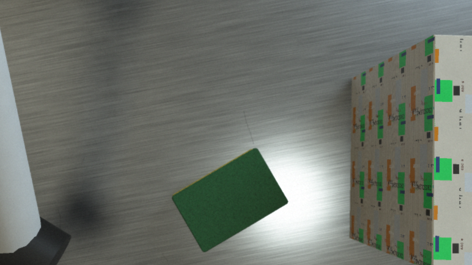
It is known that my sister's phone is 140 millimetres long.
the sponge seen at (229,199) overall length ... 94 millimetres
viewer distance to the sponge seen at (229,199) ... 611 millimetres
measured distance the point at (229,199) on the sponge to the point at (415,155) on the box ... 193 millimetres
